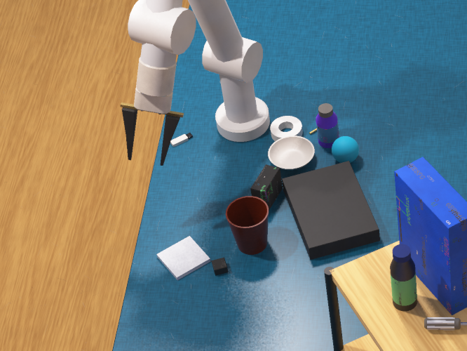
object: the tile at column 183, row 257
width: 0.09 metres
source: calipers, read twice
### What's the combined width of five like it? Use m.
0.45 metres

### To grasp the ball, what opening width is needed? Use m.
about 0.06 metres

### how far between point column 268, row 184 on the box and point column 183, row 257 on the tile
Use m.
about 0.27 metres

